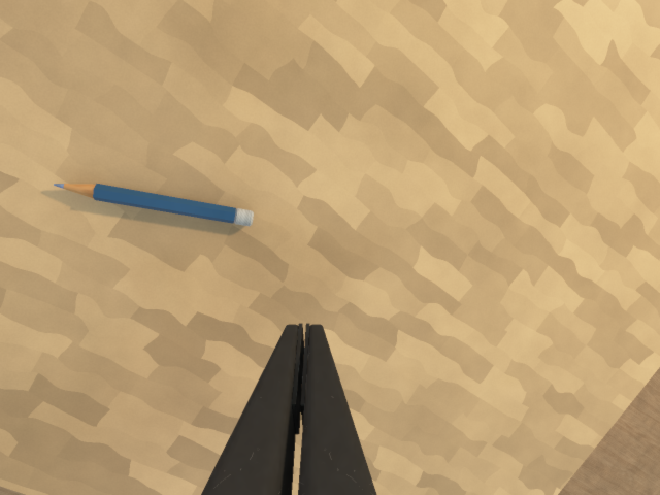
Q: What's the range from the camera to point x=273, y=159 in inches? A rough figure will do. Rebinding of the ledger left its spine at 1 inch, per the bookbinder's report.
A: Approximately 9 inches.
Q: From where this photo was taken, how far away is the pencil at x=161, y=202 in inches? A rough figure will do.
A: Approximately 9 inches.
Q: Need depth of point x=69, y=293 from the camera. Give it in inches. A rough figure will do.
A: Approximately 9 inches.
